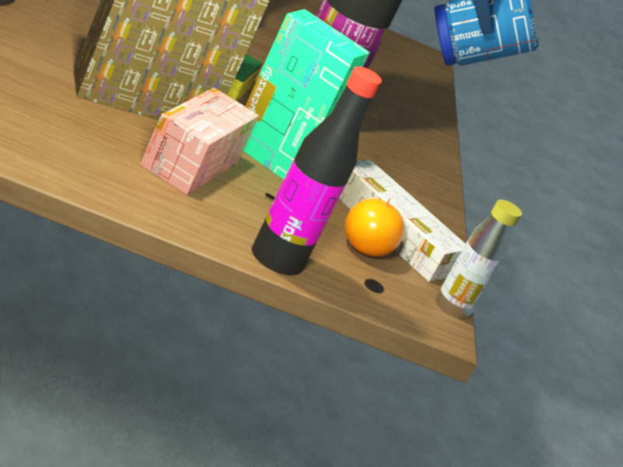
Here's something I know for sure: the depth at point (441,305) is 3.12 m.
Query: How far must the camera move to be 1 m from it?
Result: 2.12 m.
